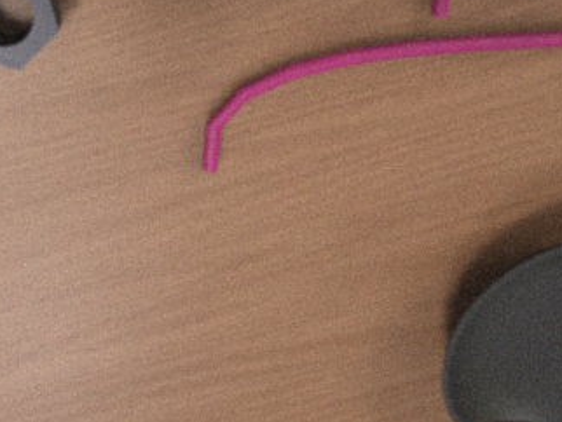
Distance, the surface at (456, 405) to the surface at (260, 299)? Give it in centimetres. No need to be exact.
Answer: 10cm
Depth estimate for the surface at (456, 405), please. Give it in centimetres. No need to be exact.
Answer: 33cm
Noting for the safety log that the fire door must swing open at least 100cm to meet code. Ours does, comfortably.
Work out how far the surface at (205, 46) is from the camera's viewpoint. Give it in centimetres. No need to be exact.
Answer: 25cm
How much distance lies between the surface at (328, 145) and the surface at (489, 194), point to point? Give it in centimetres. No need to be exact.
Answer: 7cm
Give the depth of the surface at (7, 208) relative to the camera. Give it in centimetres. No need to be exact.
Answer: 27cm
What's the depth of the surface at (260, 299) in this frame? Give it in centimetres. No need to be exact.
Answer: 31cm
